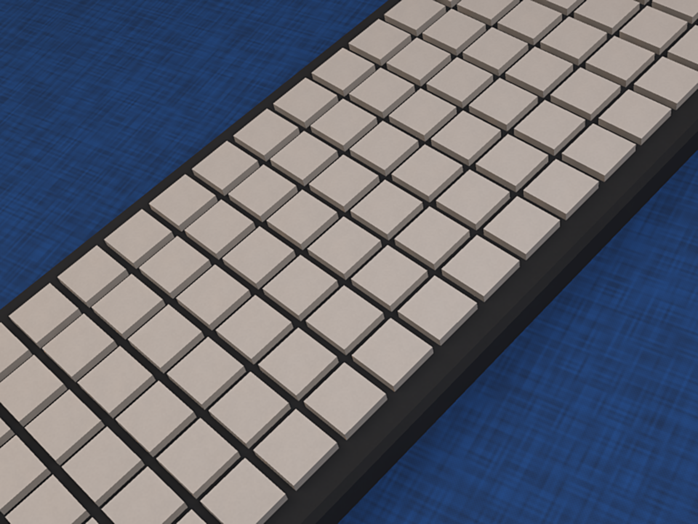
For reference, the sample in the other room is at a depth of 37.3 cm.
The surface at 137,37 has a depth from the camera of 41.7 cm.
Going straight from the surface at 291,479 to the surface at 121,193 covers 14.5 cm.
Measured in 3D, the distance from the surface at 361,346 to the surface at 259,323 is 3.2 cm.
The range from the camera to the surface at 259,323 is 29.4 cm.
